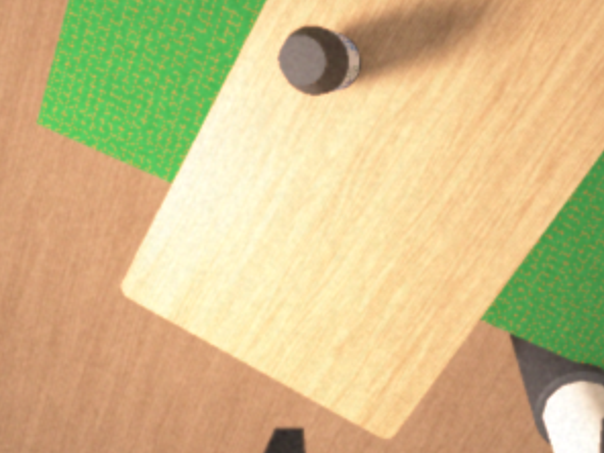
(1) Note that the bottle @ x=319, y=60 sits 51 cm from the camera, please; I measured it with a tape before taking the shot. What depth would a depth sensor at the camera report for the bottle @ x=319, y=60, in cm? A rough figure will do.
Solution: 51 cm.
